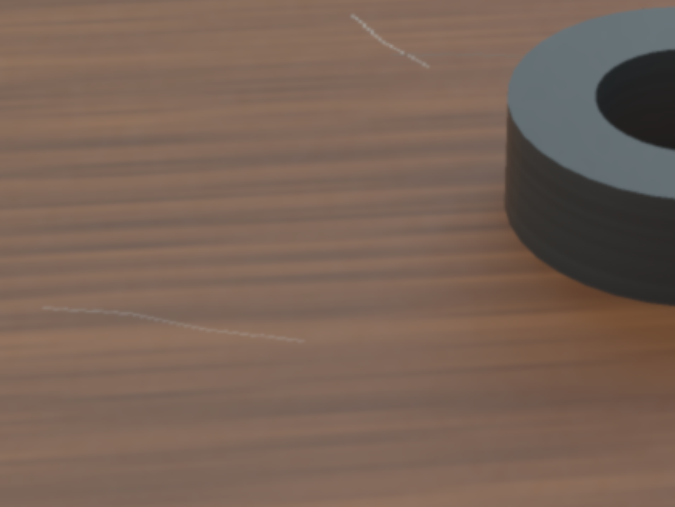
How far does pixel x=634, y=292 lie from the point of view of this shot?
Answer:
22.7 inches
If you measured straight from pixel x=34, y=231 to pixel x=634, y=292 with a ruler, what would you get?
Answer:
3.7 inches
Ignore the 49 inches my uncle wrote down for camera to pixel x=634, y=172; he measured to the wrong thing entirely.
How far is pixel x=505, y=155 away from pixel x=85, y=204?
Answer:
2.6 inches
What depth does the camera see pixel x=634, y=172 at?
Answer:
22.5 inches
